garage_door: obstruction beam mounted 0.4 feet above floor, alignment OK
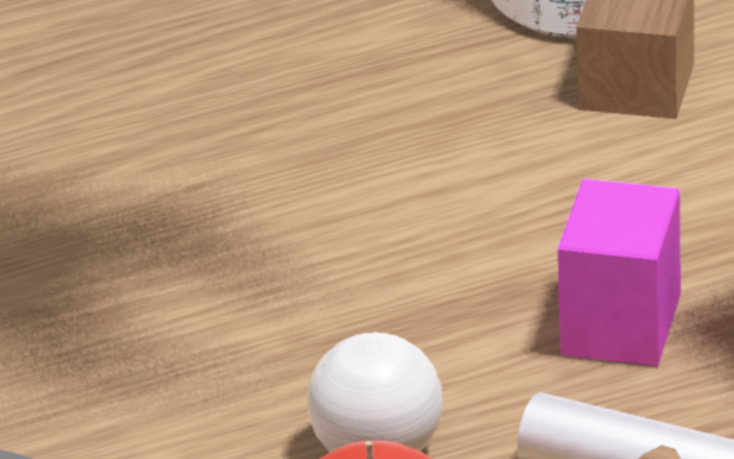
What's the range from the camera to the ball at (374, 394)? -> That's 4.9 feet.
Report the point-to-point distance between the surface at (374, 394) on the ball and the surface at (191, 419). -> Straight line: 0.3 feet.
